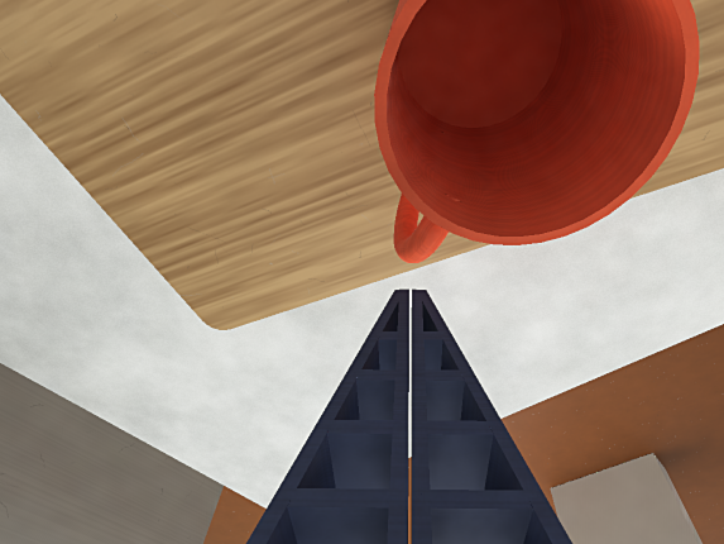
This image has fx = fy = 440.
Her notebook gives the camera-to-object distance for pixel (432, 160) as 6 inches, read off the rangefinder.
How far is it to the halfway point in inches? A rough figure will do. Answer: 3 inches
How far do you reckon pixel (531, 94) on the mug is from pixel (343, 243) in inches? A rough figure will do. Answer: roughly 5 inches
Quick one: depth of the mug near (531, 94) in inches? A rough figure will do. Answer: roughly 7 inches
